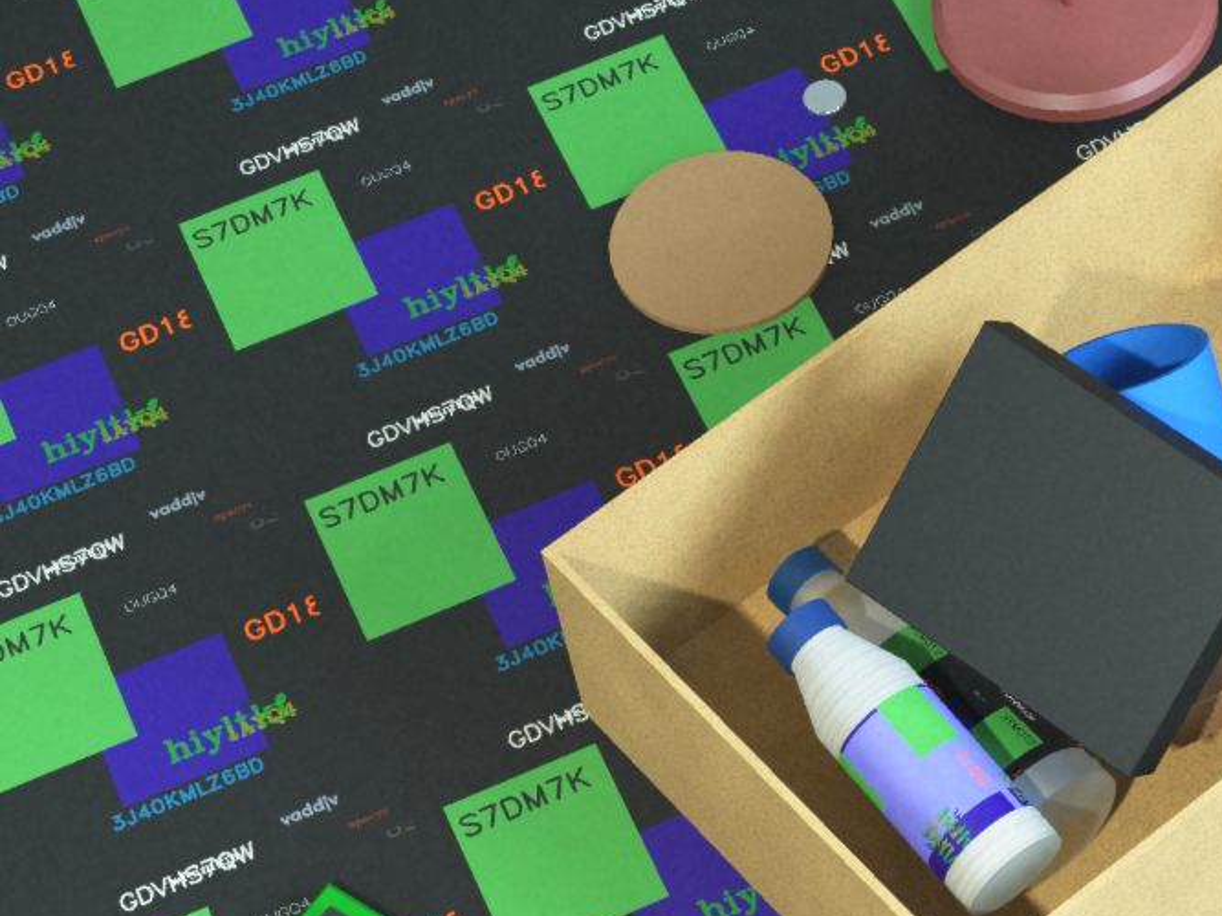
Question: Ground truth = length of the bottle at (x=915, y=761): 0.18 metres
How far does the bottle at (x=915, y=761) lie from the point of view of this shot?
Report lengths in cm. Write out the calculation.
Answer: Actual size = 18.0 cm (your figure)
Opposite edges: (789, 616), (1025, 887)
Apparent size = √((1025 - 789)² + (887 - 616)²) = 359 px
Focal length ≈ 4170 px
Depth = focal length · actual size / apparent size = 4170 · 18.0 / 359 = 209.1 cm
